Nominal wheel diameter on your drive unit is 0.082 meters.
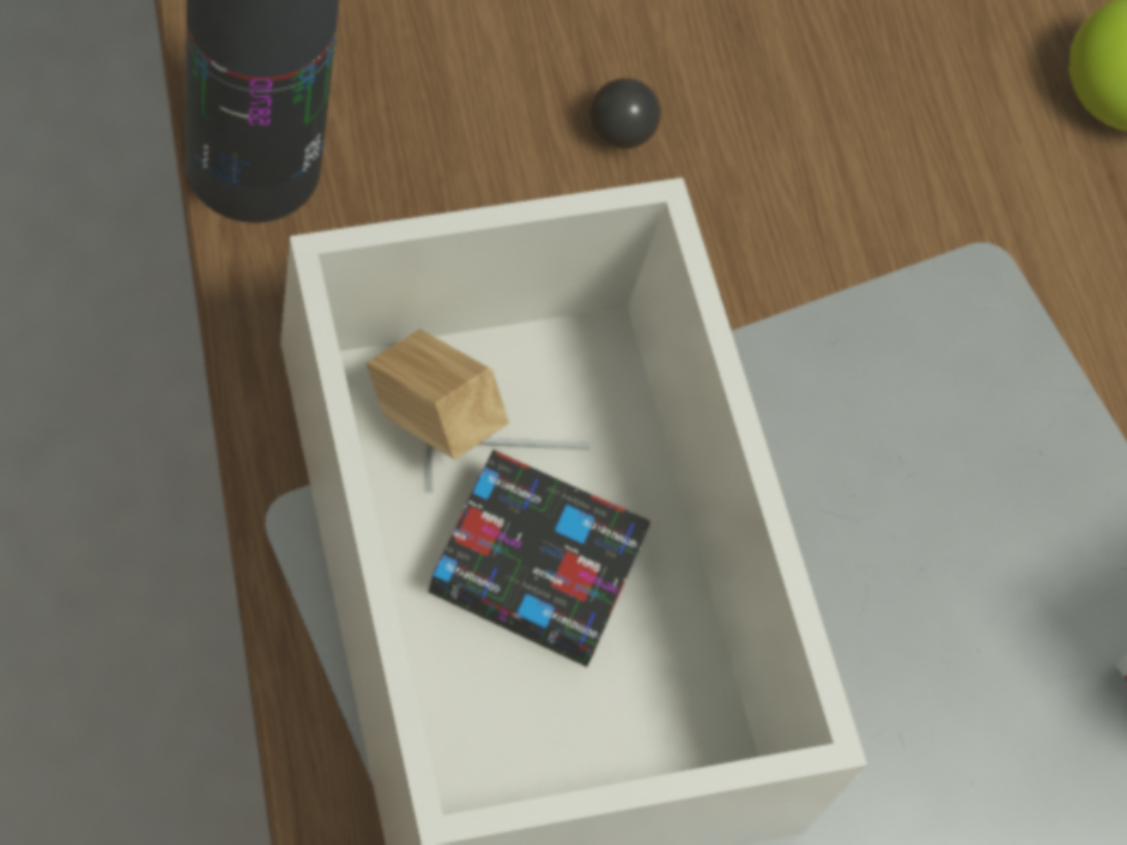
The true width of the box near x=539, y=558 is 0.086 meters.
